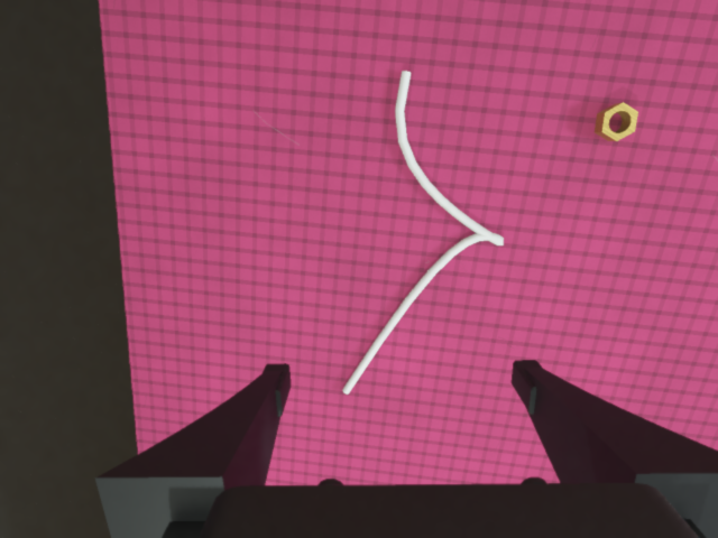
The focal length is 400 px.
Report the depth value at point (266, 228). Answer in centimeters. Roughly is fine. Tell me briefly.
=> 29cm.
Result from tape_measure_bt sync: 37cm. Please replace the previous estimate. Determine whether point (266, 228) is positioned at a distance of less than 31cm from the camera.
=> no
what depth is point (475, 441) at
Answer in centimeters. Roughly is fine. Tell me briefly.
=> 42cm from the camera.
